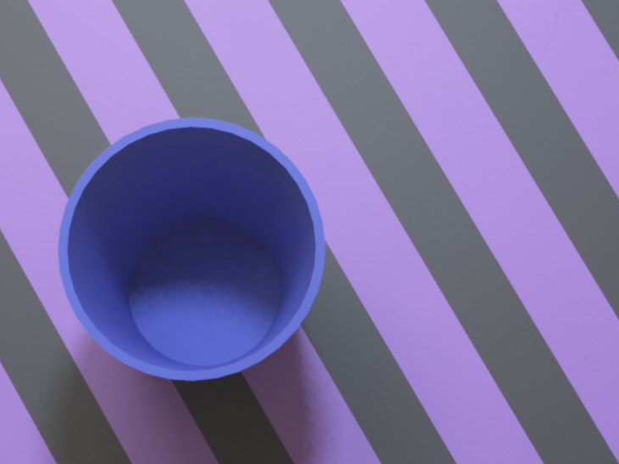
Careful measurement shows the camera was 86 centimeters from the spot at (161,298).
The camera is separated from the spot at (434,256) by 86.7 centimeters.
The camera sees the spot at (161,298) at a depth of 86 centimeters.
